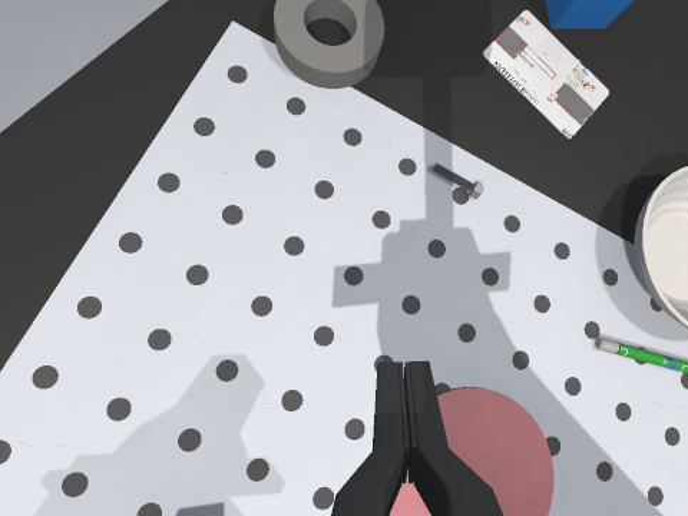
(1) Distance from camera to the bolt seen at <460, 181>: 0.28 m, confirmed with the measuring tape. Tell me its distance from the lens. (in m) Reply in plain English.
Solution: Relative to the camera, the bolt seen at <460, 181> sits at a depth of 0.28 m.
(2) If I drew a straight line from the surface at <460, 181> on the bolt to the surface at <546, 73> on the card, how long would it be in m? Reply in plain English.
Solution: The segment joining the surface at <460, 181> on the bolt and the surface at <546, 73> on the card has a length of 0.11 m.
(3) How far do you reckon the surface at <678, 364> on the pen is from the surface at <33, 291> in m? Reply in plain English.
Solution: The direct distance between the surface at <678, 364> on the pen and the surface at <33, 291> works out to 0.38 m.
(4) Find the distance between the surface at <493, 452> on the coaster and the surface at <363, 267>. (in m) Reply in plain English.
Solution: Taking depth into account, the surface at <493, 452> on the coaster and the surface at <363, 267> are 0.132 m apart.
